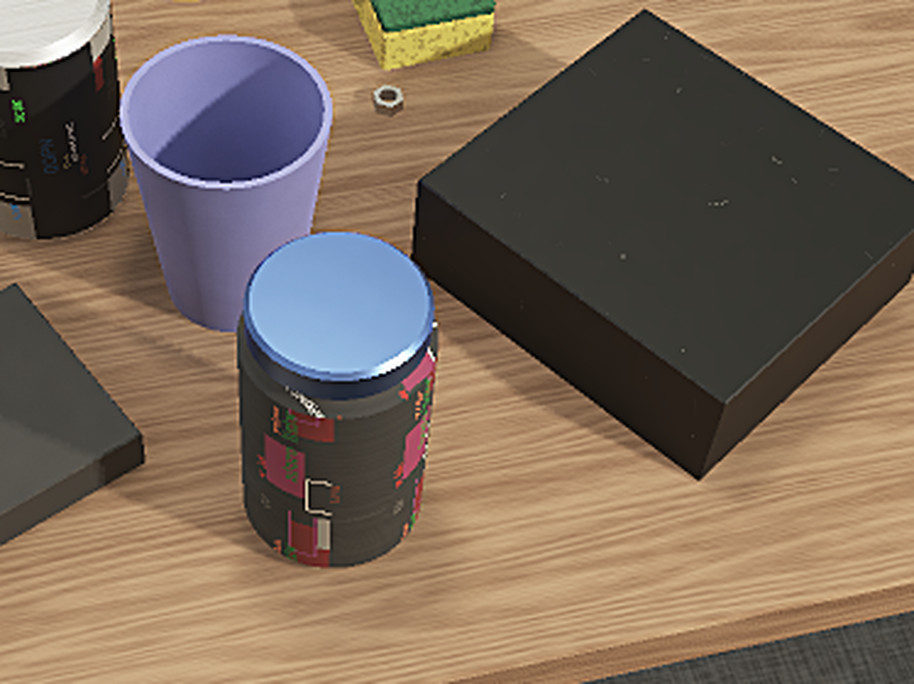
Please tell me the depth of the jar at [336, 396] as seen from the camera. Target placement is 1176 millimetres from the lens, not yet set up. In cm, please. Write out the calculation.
Actual size ≈ 6.7 cm
Edge pixels: (240, 400), (431, 400)
Size in the image = 431 - 240 = 191 px
Focal length ≈ 1770 px
Depth = focal length * actual size / size in the image = 1770 * 6.7 / 191 = 62.1 cm
